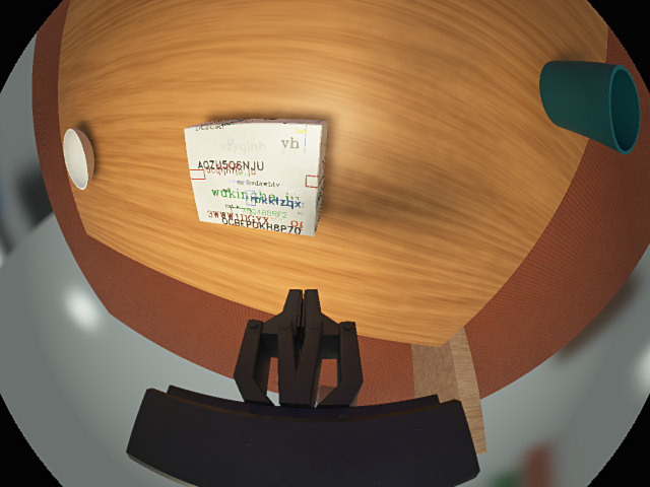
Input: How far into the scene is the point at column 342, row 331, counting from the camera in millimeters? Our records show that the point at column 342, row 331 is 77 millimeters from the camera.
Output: Depth: 77 millimeters.
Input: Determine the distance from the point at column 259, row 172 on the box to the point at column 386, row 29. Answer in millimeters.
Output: Straight line: 117 millimeters.
